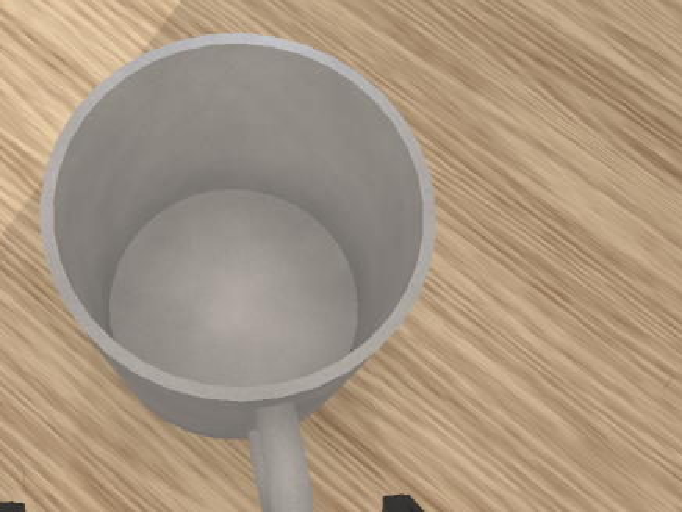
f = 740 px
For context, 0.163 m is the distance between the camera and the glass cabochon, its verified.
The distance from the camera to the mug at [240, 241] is 0.259 m.
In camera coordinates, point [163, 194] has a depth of 0.247 m.
